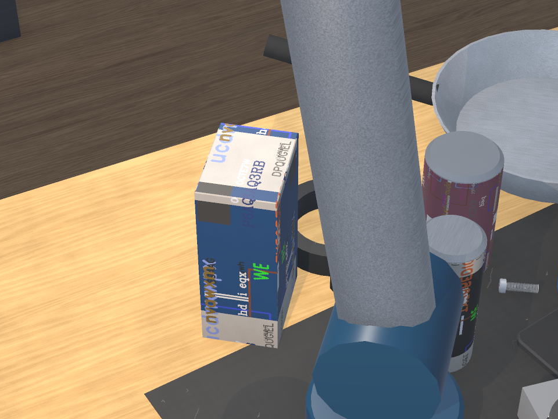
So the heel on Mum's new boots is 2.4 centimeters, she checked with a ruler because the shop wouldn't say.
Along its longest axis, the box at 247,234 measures 18.1 centimeters.
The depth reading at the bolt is 118.7 centimeters.
